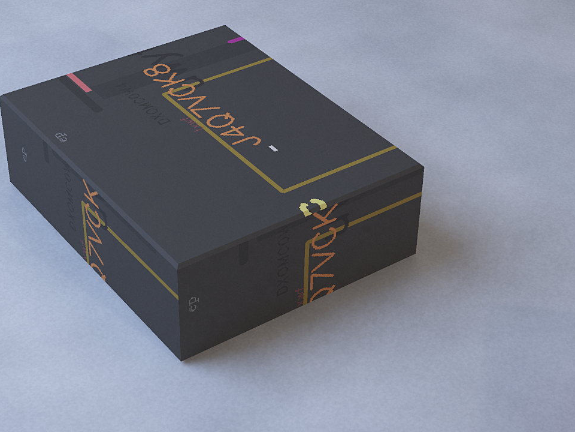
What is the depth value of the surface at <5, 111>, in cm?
roughly 32 cm
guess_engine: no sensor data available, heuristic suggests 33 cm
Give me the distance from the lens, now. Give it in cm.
roughly 32 cm
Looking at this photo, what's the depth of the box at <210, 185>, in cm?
roughly 28.9 cm
